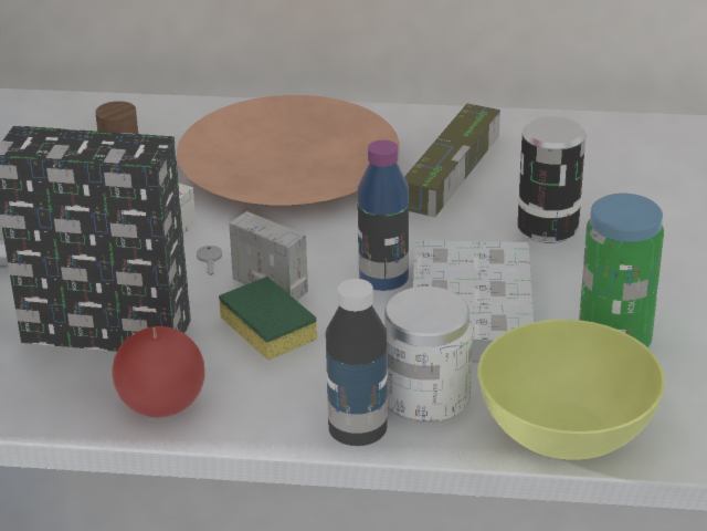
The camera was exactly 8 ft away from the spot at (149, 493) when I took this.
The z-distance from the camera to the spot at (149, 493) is 8 ft.
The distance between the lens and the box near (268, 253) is 5 ft.
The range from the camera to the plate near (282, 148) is 6 ft.
